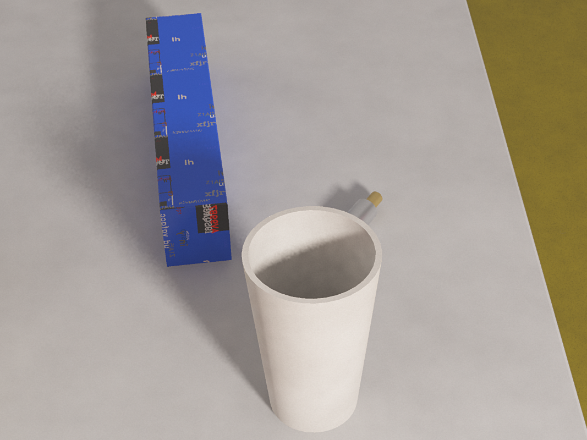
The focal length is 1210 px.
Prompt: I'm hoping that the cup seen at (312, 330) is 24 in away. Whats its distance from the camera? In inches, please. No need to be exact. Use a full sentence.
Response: Seen from the camera, the cup seen at (312, 330) lies at a depth of 22 in.

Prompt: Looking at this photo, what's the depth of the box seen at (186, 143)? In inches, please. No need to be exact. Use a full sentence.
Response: The camera is separated from the box seen at (186, 143) by 29 in.

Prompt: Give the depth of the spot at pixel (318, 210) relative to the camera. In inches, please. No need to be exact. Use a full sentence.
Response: The distance from the camera to the spot at pixel (318, 210) is 23 in.

